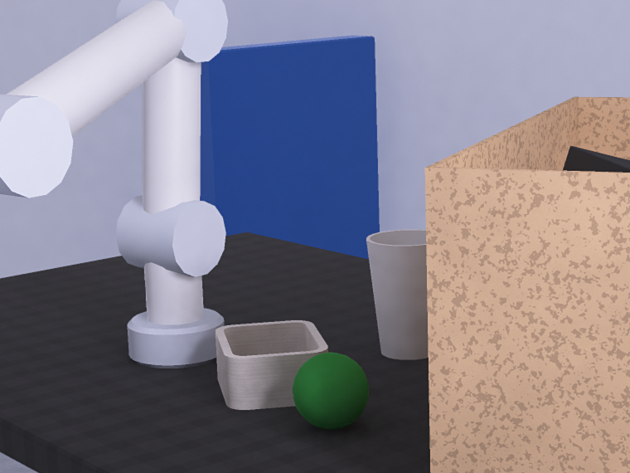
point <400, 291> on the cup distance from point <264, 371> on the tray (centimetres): 16
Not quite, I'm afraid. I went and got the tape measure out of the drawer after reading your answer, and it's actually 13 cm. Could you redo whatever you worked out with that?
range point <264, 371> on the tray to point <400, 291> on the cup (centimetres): 13
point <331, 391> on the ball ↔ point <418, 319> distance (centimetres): 16
